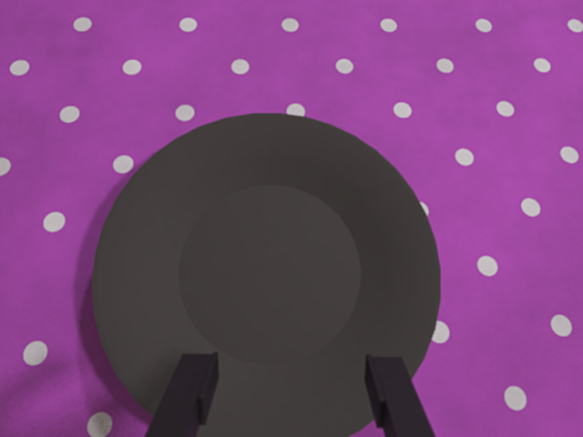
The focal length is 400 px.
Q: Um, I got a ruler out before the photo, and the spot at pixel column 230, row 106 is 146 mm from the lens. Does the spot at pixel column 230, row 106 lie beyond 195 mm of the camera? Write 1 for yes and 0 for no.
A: 0
